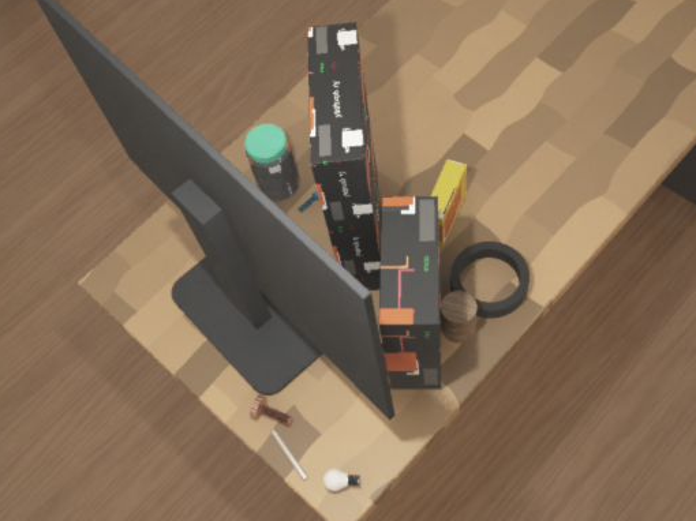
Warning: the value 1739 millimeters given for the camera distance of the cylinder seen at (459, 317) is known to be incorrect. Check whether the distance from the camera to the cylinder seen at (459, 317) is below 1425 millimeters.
Yes

